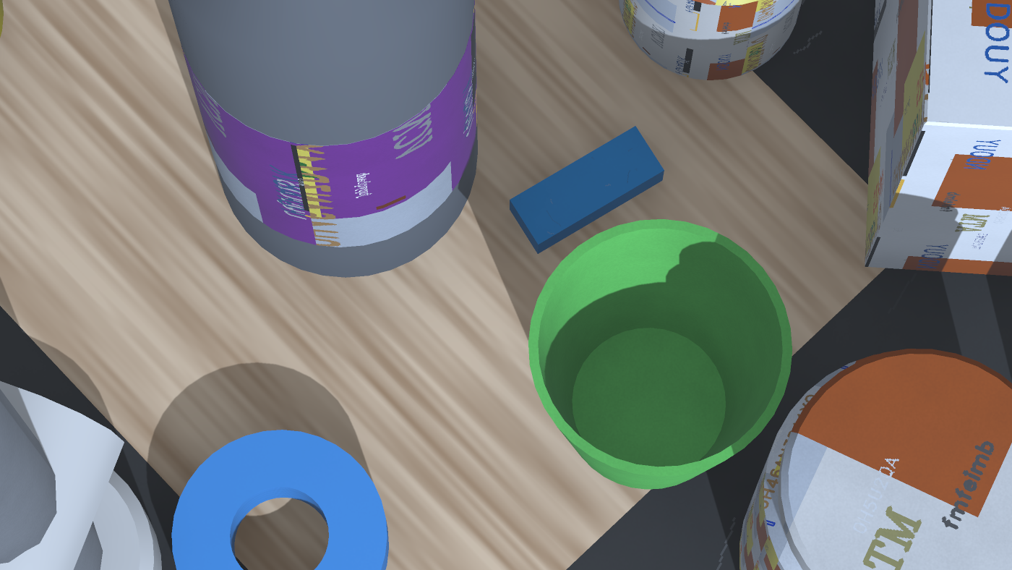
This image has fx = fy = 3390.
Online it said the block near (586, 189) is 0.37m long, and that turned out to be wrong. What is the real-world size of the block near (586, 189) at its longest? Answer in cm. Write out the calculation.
Distance ≈ 112.9 cm
Edge pixels: (521, 228), (651, 151)
Apparent span = √((651 − 521)² + (228 − 151)²) = 151 px
Real span = distance × apparent span ÷ focal length = 112.9 × 151 ÷ 3390 = 5.0 cm
